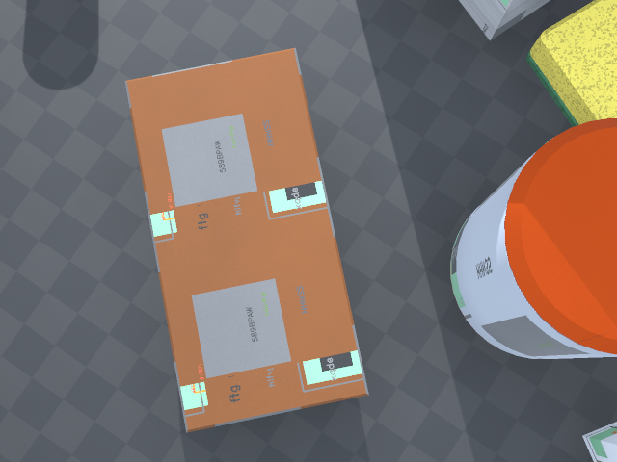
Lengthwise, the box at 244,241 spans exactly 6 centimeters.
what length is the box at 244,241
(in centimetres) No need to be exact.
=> 6 centimeters.
